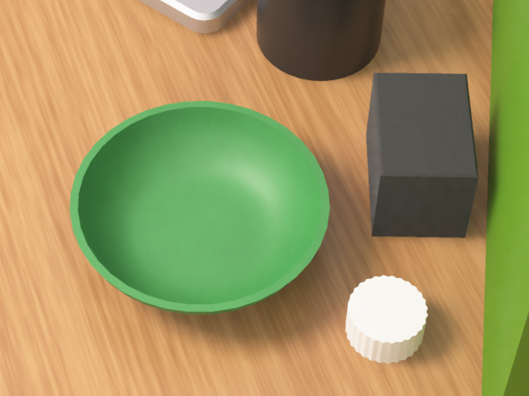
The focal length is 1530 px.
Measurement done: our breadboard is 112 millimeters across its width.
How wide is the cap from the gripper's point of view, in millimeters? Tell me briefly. Measured across, the cap comes to 27 millimeters.
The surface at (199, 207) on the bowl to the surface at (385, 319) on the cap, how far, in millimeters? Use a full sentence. The Euclidean distance from the surface at (199, 207) on the bowl to the surface at (385, 319) on the cap measures 86 millimeters.
